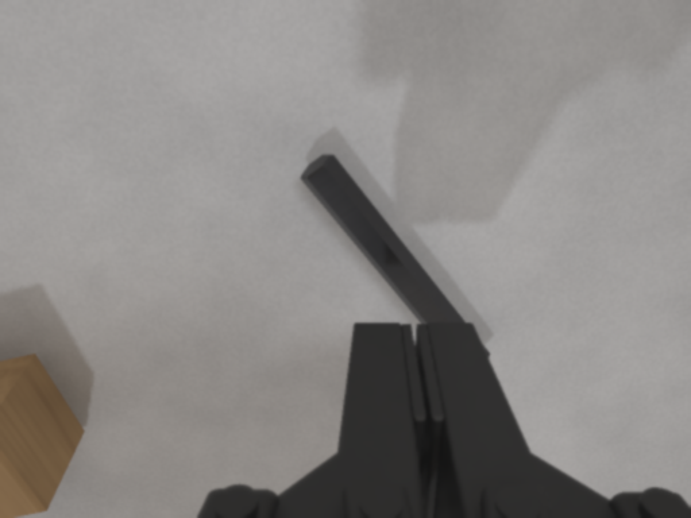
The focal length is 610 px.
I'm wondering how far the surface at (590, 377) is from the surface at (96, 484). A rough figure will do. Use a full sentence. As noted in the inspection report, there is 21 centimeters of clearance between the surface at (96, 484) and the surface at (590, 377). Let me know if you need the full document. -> The straight-line distance between the surface at (96, 484) and the surface at (590, 377) is 21 centimeters.
